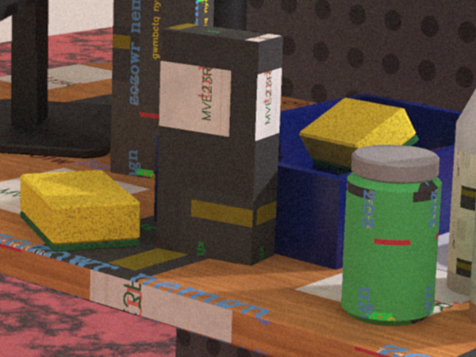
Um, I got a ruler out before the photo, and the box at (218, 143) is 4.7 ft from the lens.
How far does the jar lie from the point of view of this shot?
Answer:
4.2 ft
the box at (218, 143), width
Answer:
0.3 ft
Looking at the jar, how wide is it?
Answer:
0.2 ft
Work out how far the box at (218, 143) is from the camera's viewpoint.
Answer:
4.7 ft
